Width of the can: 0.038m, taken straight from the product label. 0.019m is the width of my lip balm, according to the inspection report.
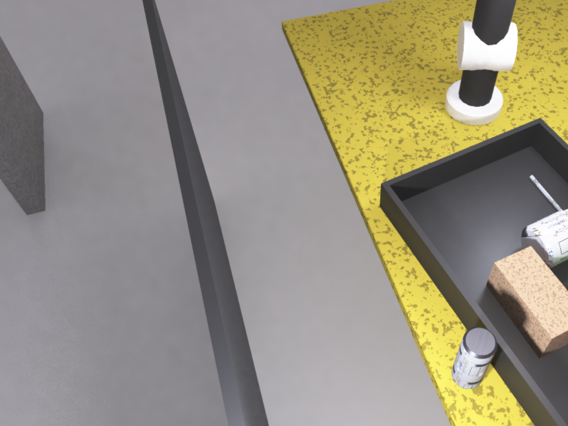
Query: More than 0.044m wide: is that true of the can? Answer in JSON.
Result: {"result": false}
